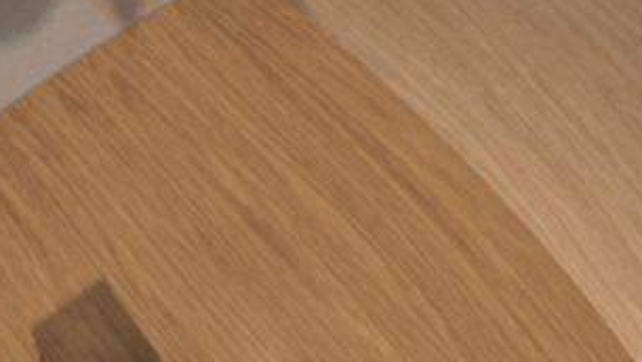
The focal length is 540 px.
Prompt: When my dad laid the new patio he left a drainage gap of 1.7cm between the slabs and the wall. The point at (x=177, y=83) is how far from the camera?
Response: 31.1cm.

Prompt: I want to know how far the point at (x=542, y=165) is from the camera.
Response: 132cm.

